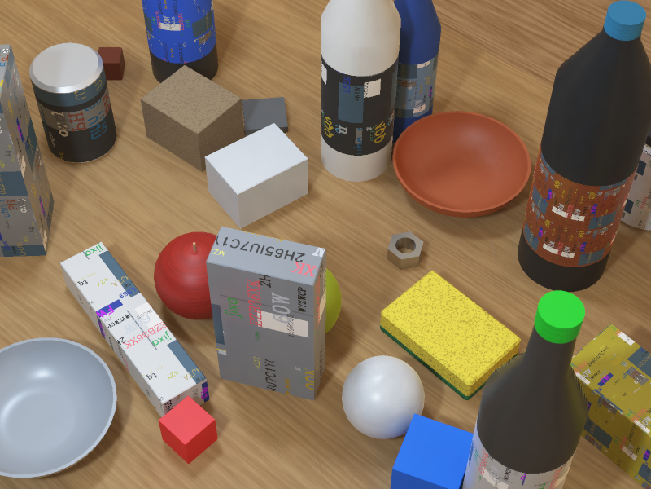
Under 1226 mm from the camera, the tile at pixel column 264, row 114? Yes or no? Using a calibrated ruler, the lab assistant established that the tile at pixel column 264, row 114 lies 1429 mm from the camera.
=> No
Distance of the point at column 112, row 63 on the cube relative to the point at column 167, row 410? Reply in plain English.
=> I get 520 mm.
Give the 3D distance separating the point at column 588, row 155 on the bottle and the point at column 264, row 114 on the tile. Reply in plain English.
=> Straight line: 471 mm.
